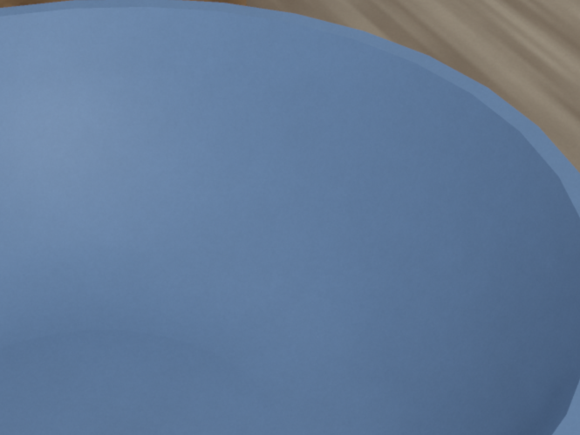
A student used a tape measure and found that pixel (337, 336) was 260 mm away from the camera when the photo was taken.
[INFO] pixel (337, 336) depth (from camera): 260 mm
